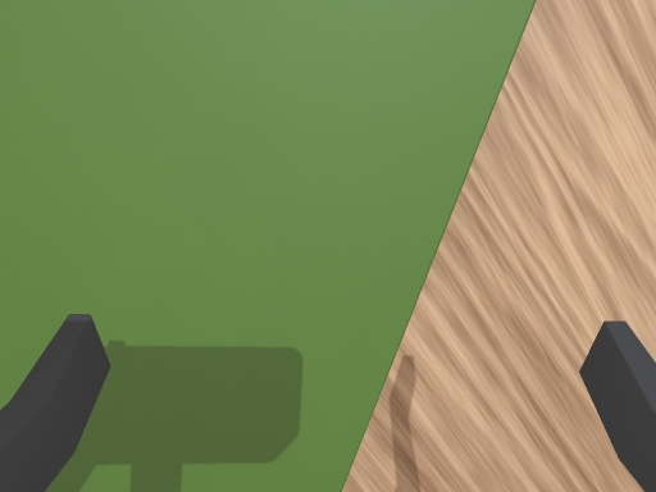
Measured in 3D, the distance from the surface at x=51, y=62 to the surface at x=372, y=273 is 10 centimetres.
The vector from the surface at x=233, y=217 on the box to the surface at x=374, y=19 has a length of 6 centimetres.
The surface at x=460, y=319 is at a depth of 20 centimetres.
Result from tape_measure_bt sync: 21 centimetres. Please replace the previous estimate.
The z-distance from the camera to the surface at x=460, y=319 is 21 centimetres.
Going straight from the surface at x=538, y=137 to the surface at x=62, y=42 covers 16 centimetres.
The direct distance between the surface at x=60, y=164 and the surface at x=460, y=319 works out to 15 centimetres.
